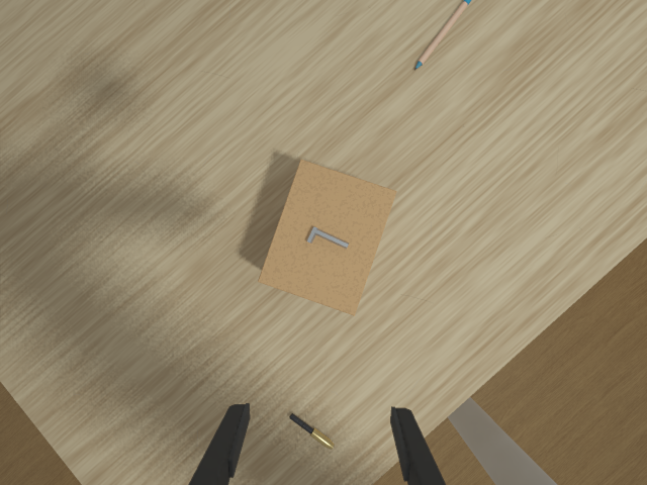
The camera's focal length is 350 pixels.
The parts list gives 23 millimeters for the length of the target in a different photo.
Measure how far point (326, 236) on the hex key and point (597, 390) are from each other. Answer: around 1461 millimeters
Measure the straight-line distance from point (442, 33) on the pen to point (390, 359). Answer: around 381 millimeters
